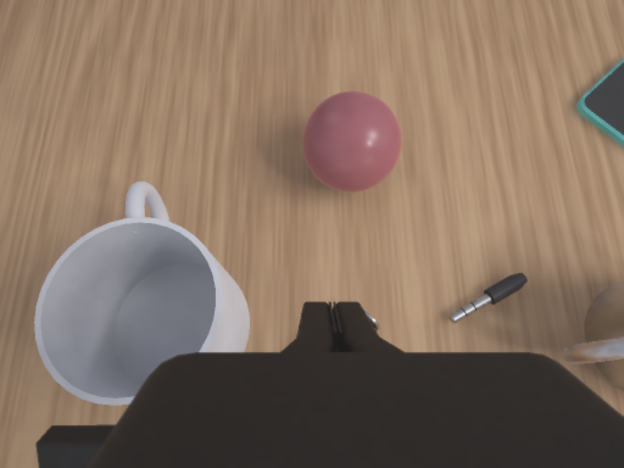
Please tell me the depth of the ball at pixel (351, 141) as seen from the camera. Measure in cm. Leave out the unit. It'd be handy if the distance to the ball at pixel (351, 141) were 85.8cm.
26.3

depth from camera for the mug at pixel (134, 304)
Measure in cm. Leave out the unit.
29.4

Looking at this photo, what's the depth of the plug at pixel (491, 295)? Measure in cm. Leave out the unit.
28.2

